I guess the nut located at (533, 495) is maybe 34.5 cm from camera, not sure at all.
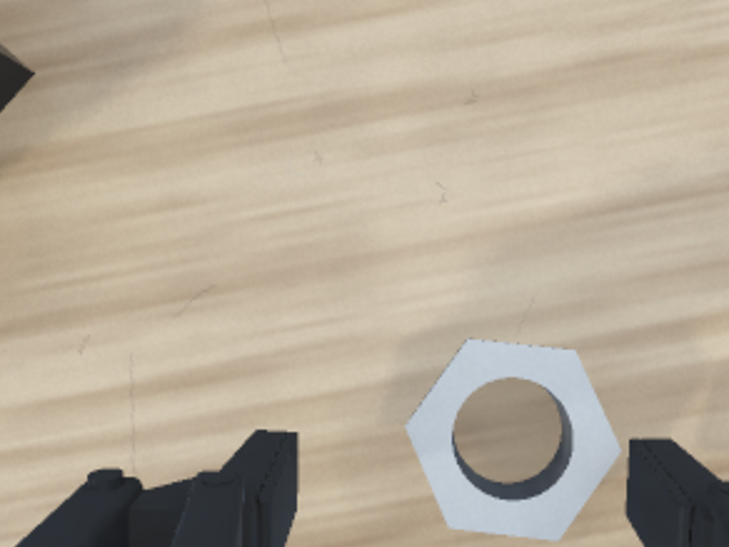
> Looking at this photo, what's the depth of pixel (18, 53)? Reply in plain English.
In camera coordinates, pixel (18, 53) has a depth of 17.5 cm.
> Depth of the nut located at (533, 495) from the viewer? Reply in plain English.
The distance from the camera to the nut located at (533, 495) is 14.1 cm.
